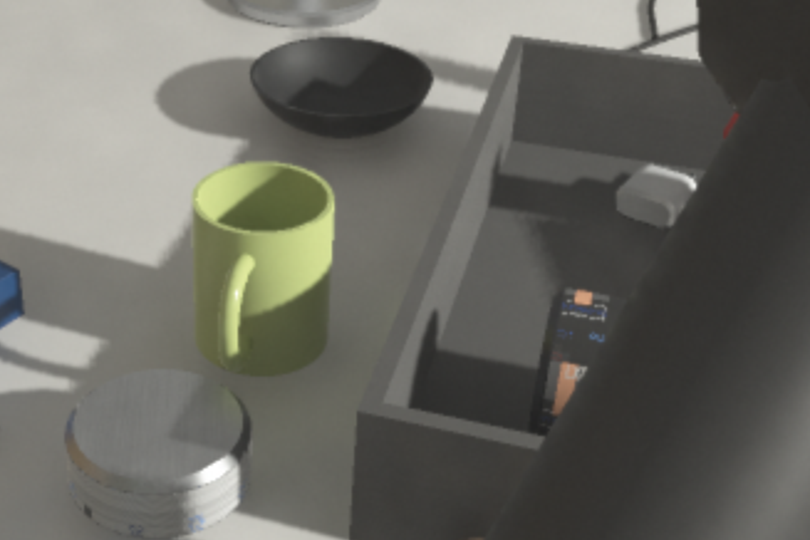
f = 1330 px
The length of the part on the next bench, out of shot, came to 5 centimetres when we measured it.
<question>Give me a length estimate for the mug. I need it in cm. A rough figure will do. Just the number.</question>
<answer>11</answer>
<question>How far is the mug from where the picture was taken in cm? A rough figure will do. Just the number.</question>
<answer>65</answer>
